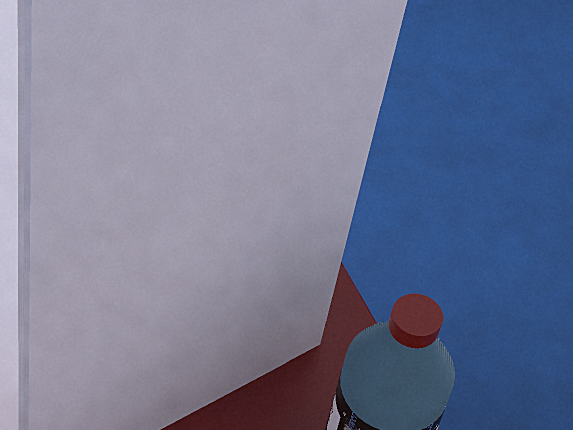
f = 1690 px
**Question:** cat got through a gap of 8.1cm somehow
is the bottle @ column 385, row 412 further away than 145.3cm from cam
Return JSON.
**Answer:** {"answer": false}

